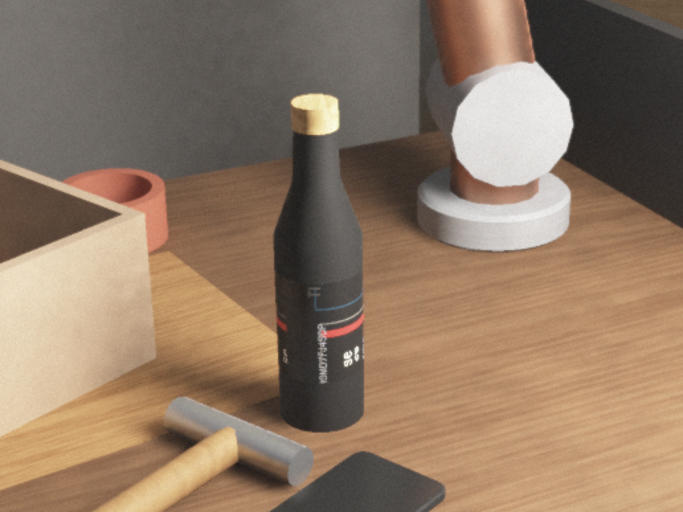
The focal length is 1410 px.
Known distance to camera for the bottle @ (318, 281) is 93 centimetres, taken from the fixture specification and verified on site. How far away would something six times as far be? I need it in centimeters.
558 centimetres.
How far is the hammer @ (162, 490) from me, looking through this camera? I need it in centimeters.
88.2 centimetres.
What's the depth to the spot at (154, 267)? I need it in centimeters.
122.5 centimetres.
